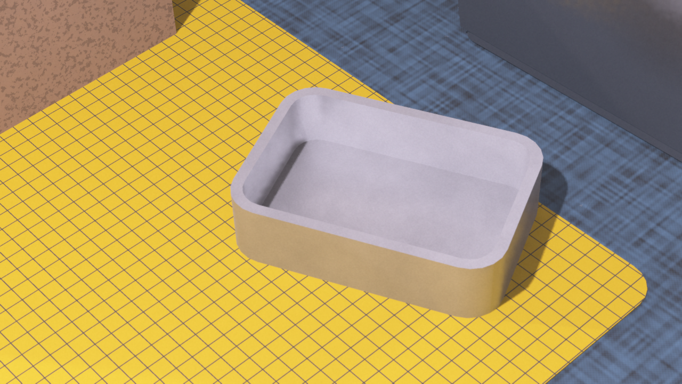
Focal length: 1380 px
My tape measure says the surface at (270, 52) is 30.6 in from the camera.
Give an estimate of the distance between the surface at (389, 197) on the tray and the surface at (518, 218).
3.2 in

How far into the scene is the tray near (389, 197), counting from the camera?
27.1 in

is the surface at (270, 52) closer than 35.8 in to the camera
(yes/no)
yes

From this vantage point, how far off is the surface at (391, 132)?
27.5 in

